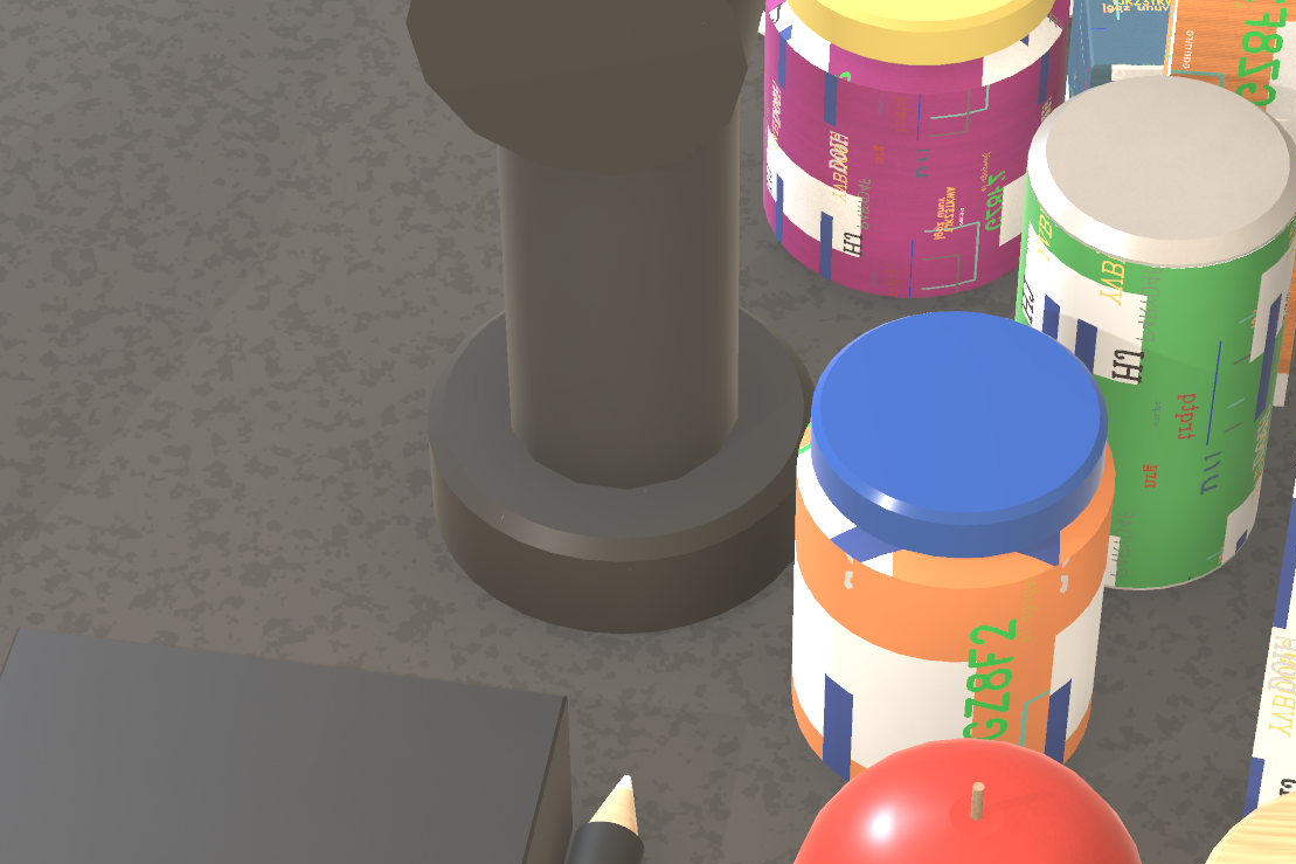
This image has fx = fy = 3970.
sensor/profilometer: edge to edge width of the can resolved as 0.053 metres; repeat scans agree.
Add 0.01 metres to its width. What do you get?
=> 0.063 metres
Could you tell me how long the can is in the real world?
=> About 0.11 metres
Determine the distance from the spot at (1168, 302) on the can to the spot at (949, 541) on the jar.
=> About 0.073 metres
